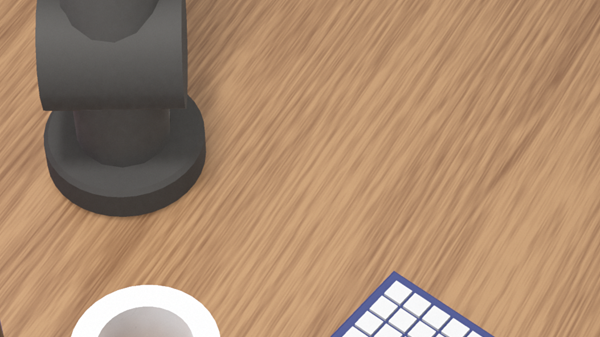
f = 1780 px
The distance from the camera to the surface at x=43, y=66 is 1.38 metres.
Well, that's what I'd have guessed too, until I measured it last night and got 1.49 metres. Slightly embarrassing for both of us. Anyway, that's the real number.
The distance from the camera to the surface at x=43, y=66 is 1.49 metres.
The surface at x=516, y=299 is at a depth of 1.56 metres.
